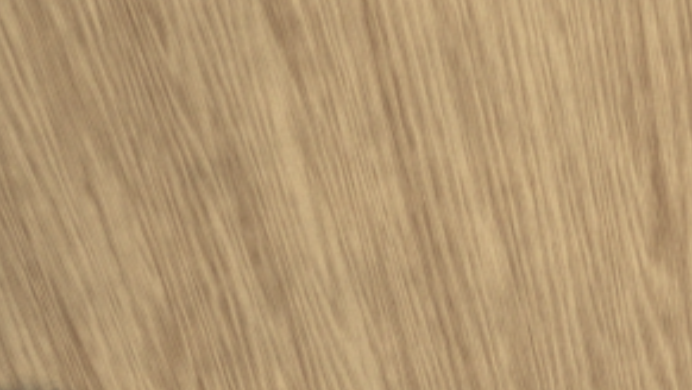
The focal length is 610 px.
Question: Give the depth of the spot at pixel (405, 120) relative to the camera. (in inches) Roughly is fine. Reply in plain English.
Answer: The camera is 10 inches from the spot at pixel (405, 120).

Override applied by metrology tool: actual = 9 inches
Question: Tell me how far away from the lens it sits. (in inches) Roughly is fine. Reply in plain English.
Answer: 9 inches from the camera.

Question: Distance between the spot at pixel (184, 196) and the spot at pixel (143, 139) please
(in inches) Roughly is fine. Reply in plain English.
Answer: 1 inch

